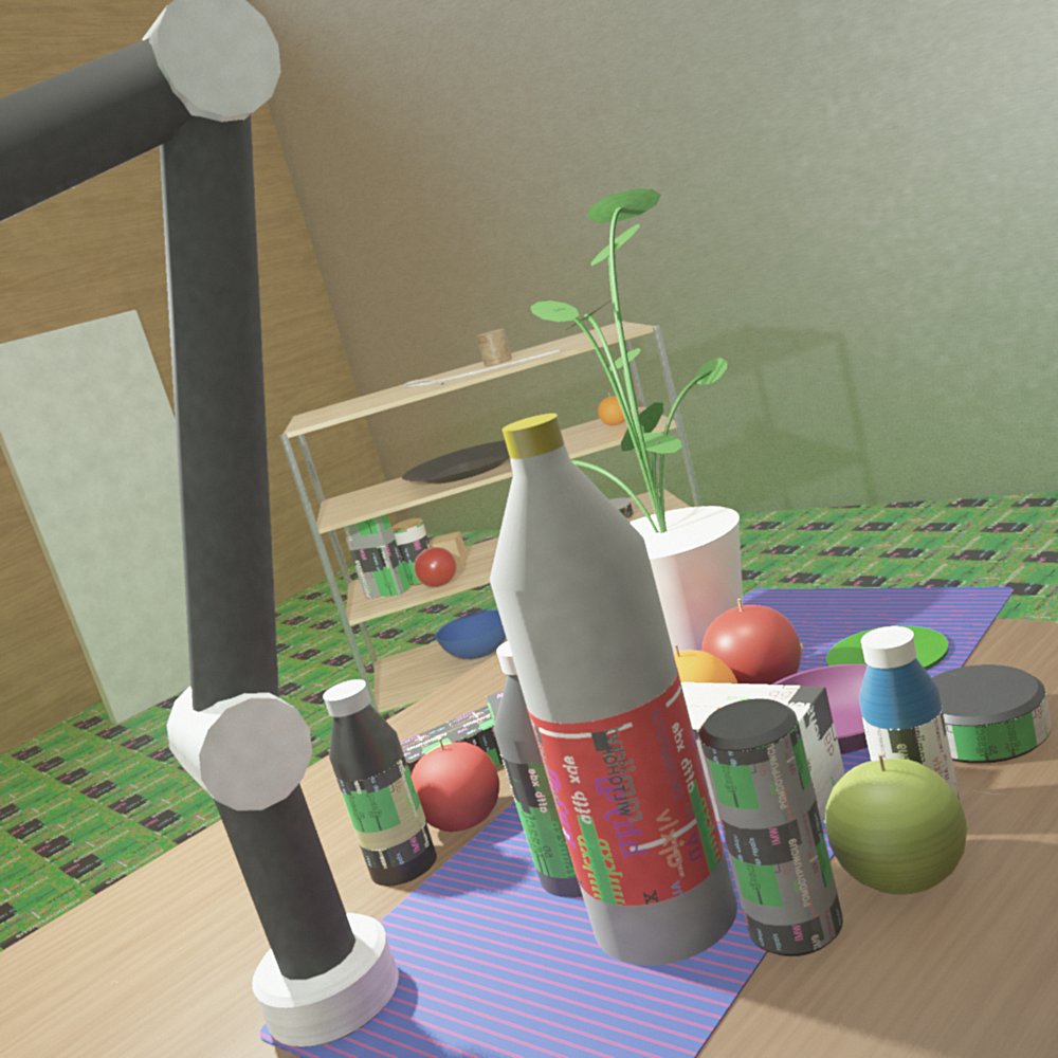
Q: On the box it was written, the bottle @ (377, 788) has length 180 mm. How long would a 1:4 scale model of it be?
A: 45 mm
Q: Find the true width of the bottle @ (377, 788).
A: Approx. 59 mm
